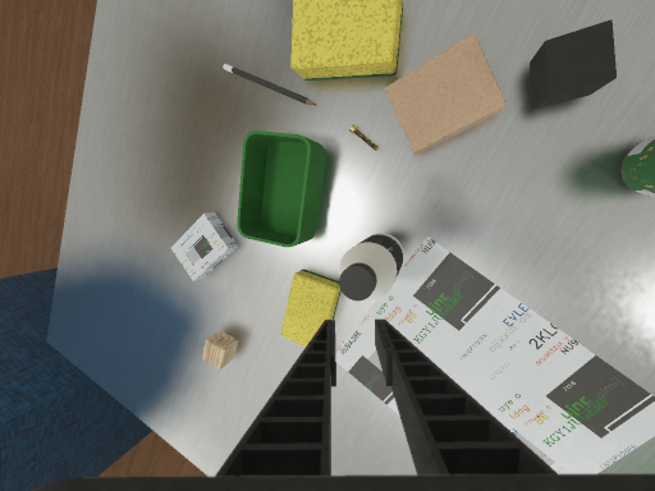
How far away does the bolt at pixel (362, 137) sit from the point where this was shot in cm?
34.4

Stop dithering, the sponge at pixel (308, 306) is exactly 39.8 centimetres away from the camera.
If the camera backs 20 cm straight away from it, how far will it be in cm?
59.8

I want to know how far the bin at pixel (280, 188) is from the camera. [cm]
41.3

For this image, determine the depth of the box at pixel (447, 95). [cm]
30.4

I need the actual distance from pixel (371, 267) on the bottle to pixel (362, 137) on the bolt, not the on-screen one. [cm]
17.6

